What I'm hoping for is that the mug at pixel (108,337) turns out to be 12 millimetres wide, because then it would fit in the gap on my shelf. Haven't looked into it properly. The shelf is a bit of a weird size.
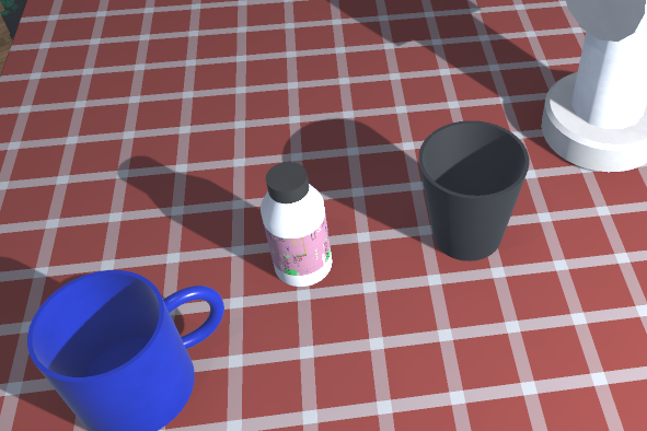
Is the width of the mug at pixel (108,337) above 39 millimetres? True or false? True.
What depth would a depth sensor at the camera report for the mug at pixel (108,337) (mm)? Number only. 545
